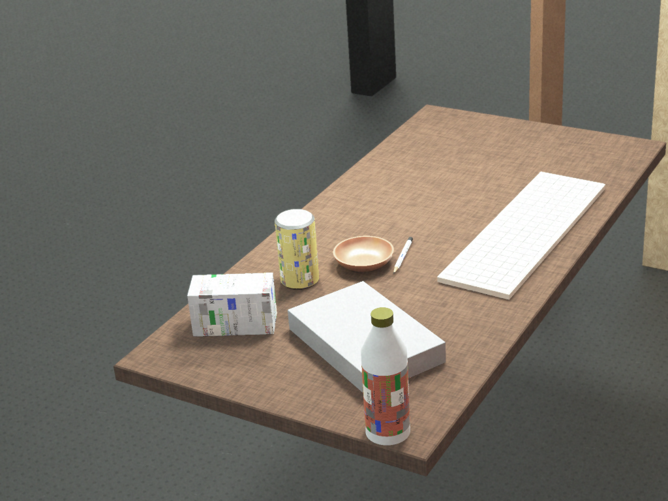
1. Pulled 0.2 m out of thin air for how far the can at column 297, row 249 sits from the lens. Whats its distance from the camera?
about 2 m
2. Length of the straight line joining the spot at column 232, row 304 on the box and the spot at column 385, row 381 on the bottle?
about 0.4 m
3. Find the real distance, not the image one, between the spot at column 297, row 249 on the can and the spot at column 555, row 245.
about 0.5 m
